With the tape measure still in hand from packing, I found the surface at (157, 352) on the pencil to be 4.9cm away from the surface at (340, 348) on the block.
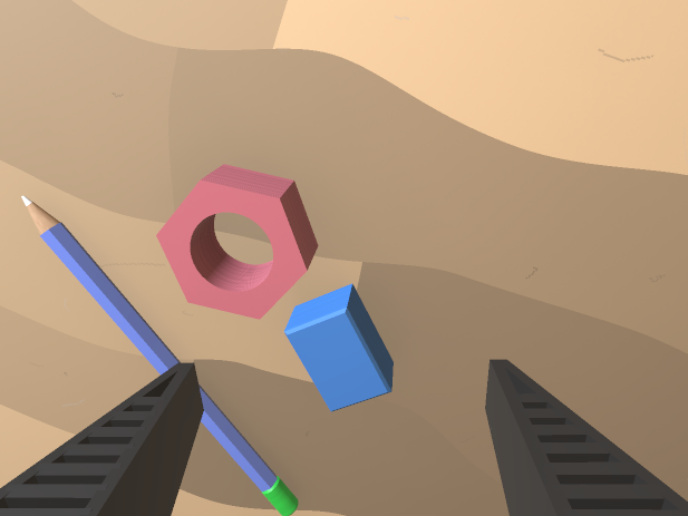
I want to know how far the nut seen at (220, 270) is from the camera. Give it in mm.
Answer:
Approximately 121 mm.
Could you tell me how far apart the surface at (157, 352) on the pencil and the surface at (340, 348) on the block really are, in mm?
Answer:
49 mm.
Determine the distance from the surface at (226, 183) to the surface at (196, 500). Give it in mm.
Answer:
Approximately 104 mm.
